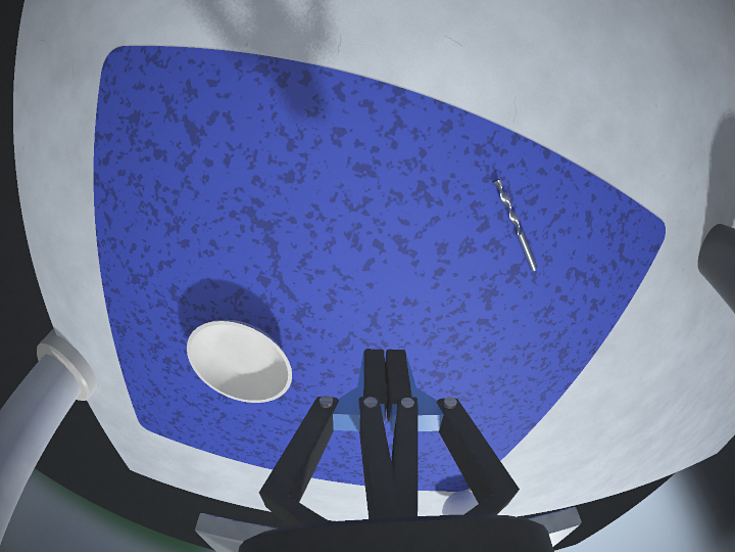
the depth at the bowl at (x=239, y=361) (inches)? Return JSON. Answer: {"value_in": 9.8}
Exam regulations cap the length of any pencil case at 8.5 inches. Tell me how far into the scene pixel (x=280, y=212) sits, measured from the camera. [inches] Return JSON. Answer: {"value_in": 7.7}
